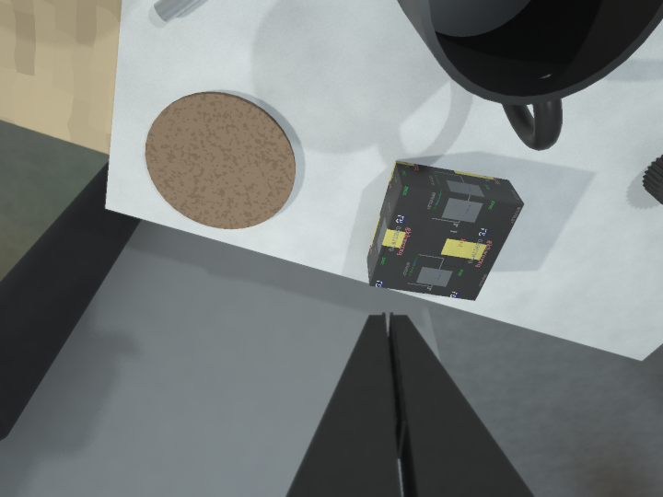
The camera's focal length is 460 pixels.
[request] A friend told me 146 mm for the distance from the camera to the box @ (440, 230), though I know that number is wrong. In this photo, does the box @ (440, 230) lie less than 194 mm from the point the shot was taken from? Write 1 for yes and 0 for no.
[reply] 0
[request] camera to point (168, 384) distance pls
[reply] 566 mm
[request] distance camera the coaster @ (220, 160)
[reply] 268 mm
